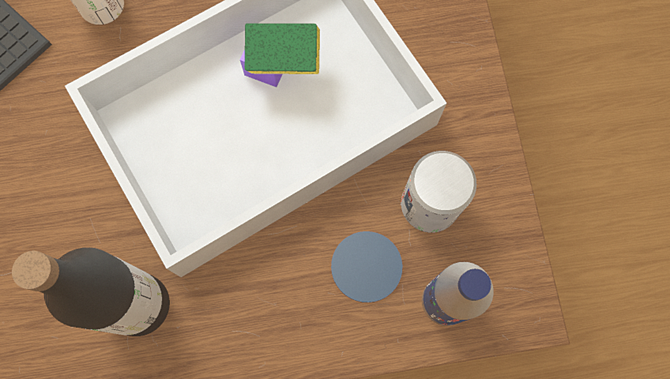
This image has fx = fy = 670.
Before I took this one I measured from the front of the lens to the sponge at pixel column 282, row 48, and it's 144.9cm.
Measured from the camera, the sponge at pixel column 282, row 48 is 144.9cm away.
